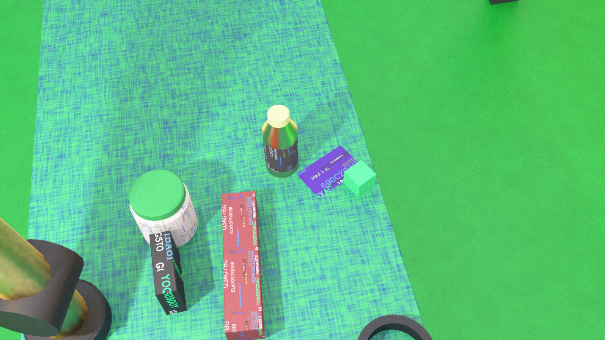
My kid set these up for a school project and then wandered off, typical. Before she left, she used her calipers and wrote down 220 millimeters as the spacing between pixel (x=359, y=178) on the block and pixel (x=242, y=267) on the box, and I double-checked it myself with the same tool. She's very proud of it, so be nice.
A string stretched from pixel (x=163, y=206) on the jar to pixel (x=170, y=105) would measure 278 millimeters.
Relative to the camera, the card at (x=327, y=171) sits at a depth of 937 millimeters.
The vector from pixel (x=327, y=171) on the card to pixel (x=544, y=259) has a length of 938 millimeters.
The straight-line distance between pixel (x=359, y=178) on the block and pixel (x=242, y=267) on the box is 220 millimeters.
